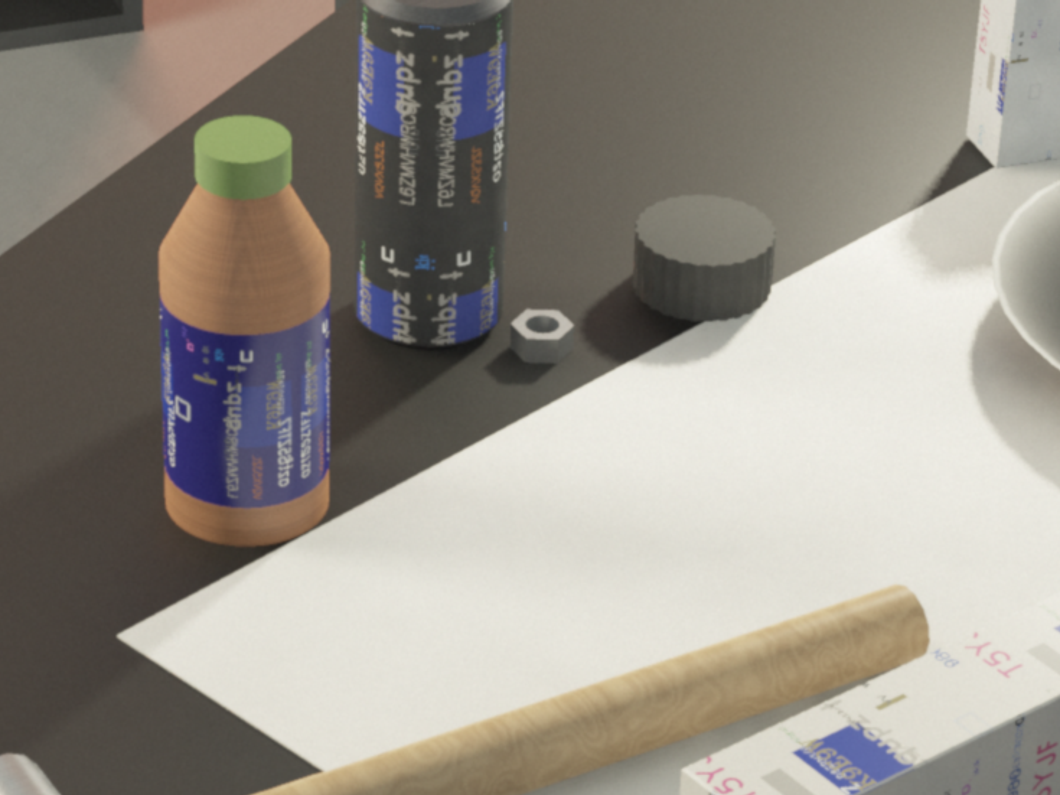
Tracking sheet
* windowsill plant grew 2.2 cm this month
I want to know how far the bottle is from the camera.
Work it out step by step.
Real size ≈ 5.4 cm
Endpoints: (160, 332), (329, 329)
Apparent size = √((329 − 160)² + (332 − 329)²) = 169 px
Focal length ≈ 3920 px
Depth = focal length × real size / apparent size = 3920 × 5.4 / 169 = 125.3 cm
